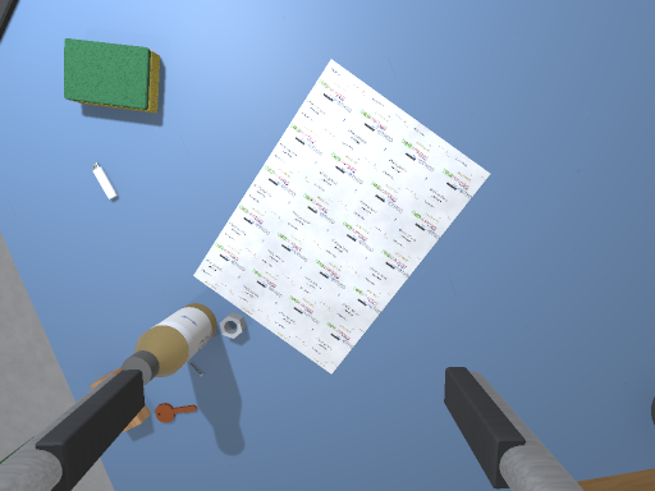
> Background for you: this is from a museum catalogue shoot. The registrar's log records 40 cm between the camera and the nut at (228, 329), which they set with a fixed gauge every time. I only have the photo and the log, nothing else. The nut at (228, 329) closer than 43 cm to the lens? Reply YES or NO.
YES
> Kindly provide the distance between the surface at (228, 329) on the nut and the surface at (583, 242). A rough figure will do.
38 cm
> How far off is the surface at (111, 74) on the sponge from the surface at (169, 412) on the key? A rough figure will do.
38 cm
